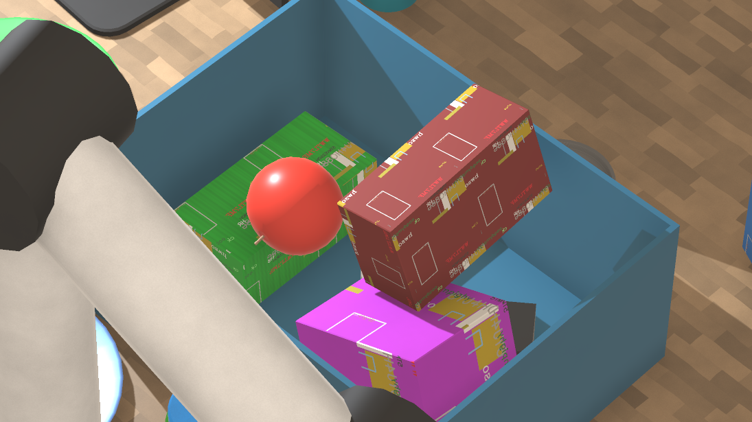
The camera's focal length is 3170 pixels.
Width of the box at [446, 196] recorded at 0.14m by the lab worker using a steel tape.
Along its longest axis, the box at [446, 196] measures 0.23m.
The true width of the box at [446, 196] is 0.14m.
